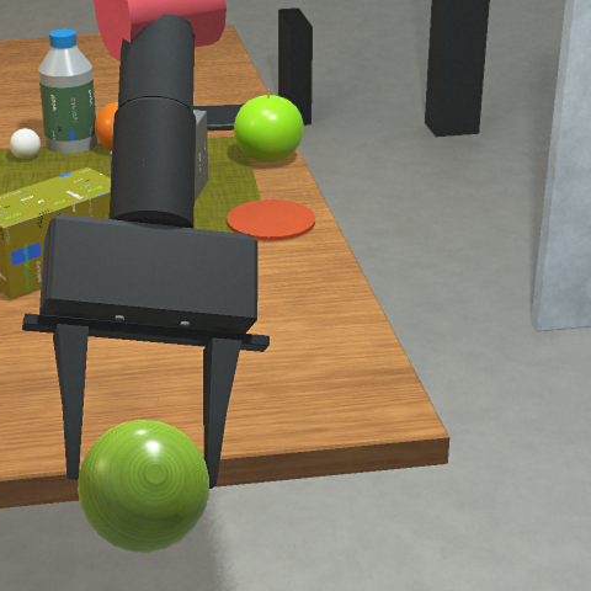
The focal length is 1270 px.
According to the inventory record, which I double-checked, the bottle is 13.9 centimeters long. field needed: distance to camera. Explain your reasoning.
True span = 13.9 cm (as stated)
Edge pixels: (62, 29), (72, 152)
Apparent span = √((72 − 62)² + (152 − 29)²) = 123 px
Distance = focal length × true span / apparent span = 1270 × 13.9 / 123 = 143.5 cm
